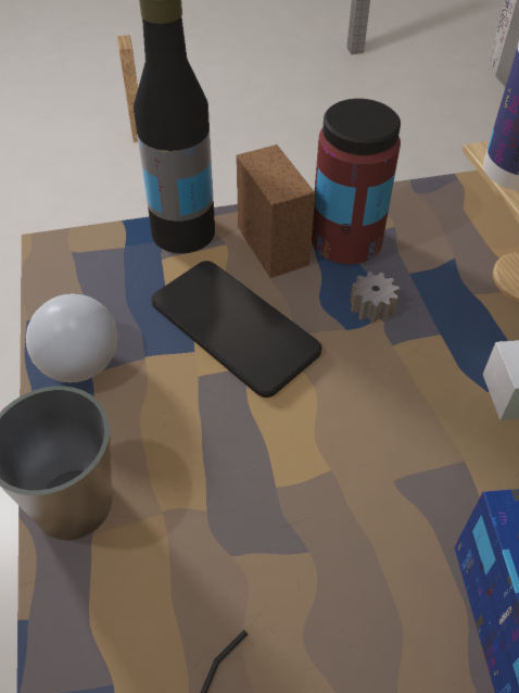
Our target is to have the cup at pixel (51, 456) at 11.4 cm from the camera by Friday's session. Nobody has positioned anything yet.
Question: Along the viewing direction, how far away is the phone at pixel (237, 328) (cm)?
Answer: roughly 57.1 cm

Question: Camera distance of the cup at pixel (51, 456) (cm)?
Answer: roughly 48 cm

